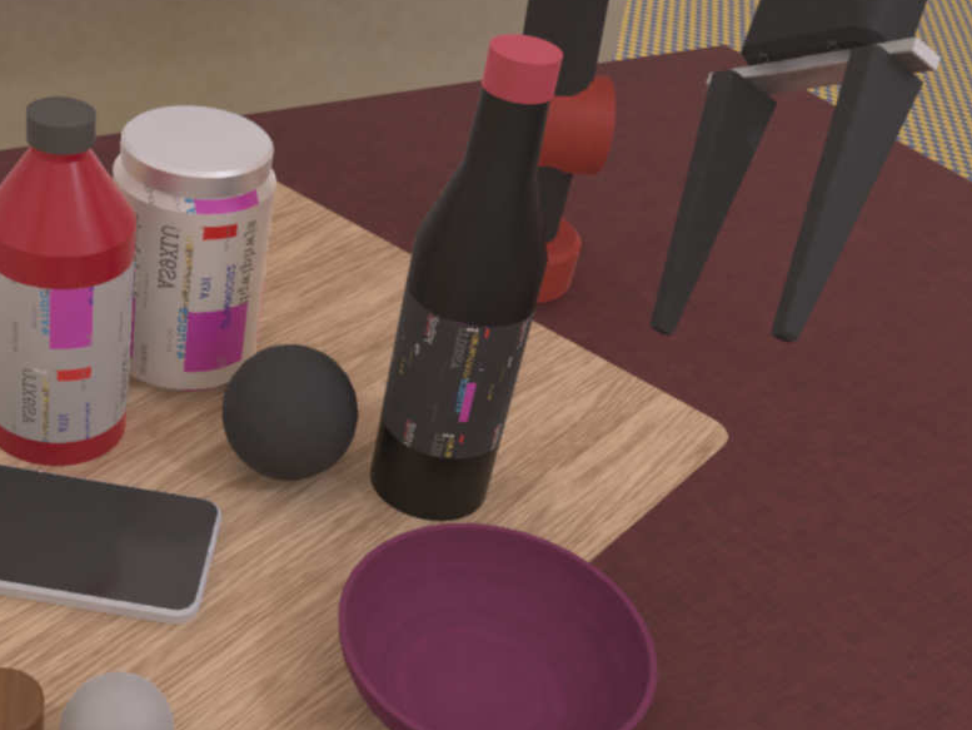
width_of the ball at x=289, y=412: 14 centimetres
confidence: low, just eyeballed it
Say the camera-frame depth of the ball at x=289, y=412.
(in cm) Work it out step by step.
Actual size ≈ 6.4 cm
Edges: (223, 412), (358, 412)
Apparent size = 358 - 223 = 135 px
Focal length ≈ 1360 px
Depth = focal length · actual size / apparent size = 1360 · 6.4 / 135 = 64.5 cm
